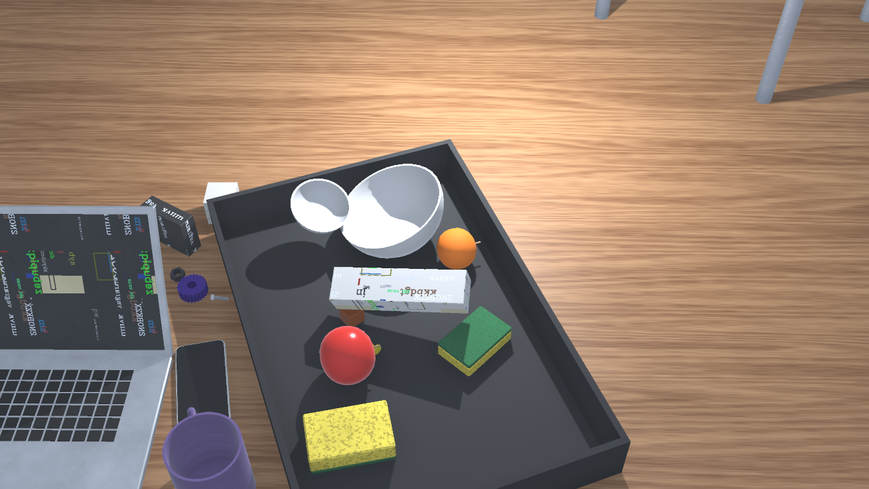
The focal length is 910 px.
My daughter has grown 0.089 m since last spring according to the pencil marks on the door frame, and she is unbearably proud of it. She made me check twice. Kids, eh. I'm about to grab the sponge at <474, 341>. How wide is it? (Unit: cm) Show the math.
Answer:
Depth ~ 127.1 cm
Endpoints: (459, 323), (489, 356)
Span in pixels = sqrt((489 - 459)**2 + (356 - 323)**2) = 45 px
Physical span = depth * span in pixels / focal length = 127.1 * 45 / 910 = 6.3 cm
